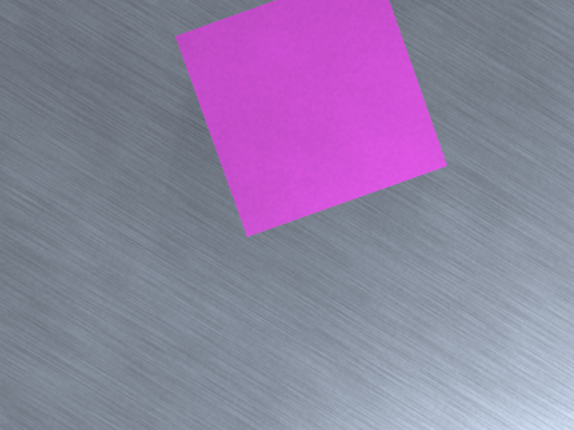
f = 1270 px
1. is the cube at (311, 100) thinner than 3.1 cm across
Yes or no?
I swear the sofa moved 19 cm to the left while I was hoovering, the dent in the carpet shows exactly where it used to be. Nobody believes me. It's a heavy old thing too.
no
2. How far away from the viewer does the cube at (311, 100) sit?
~24.8 cm
